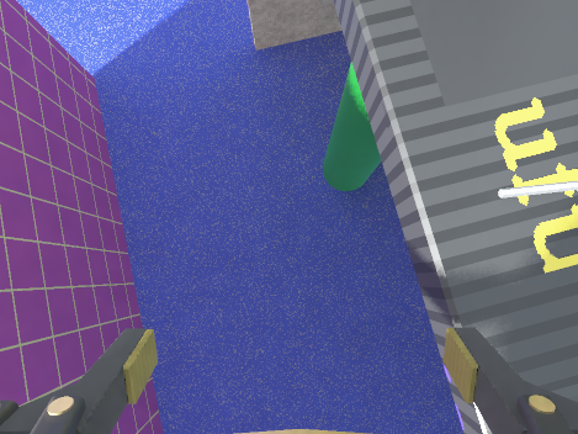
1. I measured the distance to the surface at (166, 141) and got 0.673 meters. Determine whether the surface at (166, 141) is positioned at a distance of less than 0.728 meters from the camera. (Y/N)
Y
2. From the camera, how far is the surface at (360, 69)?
about 0.15 meters
